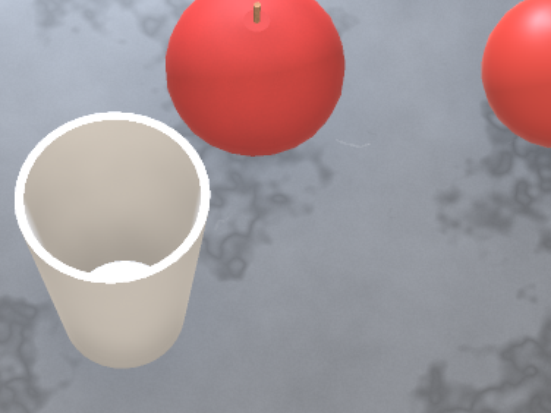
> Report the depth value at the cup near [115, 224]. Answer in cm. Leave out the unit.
67.9
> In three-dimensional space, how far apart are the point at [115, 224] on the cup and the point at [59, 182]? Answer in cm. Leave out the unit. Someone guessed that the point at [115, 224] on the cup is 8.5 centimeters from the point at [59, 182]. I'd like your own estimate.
4.4
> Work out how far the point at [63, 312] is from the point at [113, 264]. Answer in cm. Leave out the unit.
5.5
